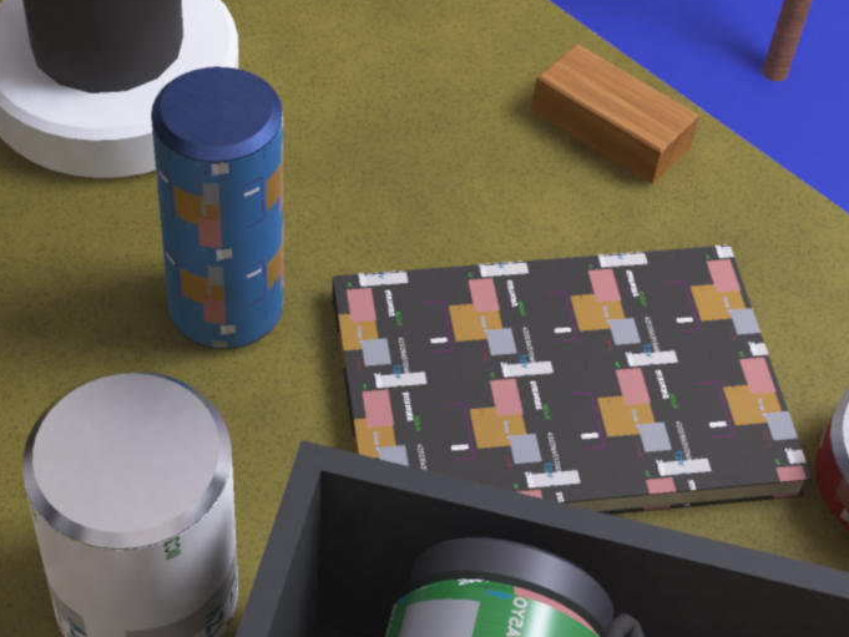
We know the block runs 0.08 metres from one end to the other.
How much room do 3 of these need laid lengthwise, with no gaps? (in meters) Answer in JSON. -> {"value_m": 0.24}
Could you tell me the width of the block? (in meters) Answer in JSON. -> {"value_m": 0.041}
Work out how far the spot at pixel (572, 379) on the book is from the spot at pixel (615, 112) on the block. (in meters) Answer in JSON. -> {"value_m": 0.156}
